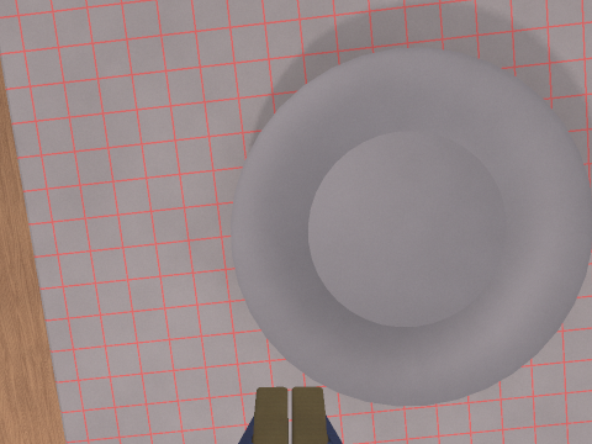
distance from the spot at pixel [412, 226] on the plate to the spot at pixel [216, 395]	14.3 cm
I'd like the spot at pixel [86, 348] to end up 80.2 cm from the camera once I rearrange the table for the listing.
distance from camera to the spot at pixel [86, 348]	30.1 cm
